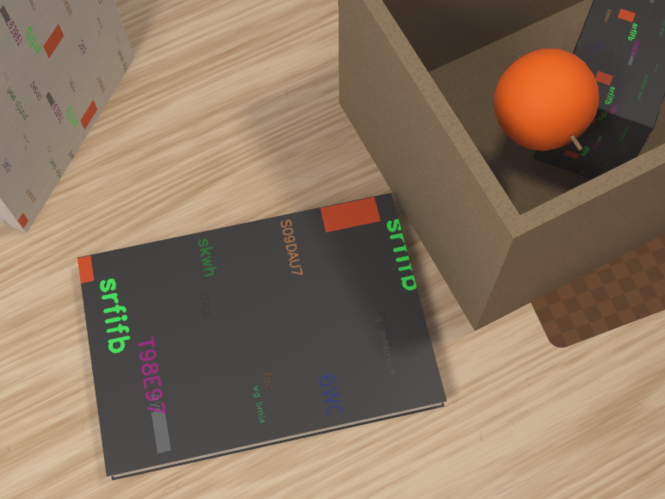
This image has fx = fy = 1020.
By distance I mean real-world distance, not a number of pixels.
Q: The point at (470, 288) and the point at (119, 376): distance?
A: approximately 23.6 centimeters
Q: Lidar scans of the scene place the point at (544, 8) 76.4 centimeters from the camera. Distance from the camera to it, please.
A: 76.4 centimeters
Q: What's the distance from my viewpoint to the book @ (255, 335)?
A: approximately 67.6 centimeters
